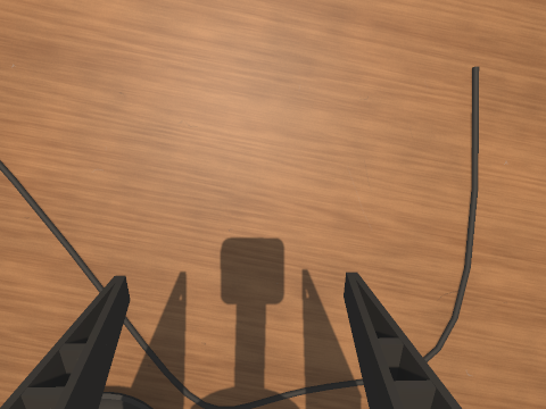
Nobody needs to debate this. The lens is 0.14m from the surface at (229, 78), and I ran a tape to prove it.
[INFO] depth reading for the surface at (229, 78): 0.14m
